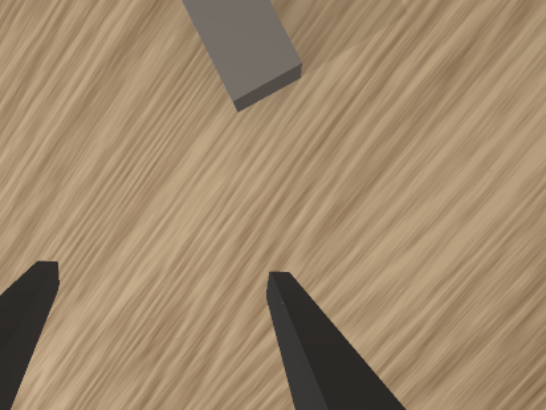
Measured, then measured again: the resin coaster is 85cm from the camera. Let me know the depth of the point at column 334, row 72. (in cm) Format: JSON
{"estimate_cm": 22}
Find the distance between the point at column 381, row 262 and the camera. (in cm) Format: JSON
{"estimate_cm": 22}
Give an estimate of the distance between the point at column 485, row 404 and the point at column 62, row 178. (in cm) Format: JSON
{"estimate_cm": 22}
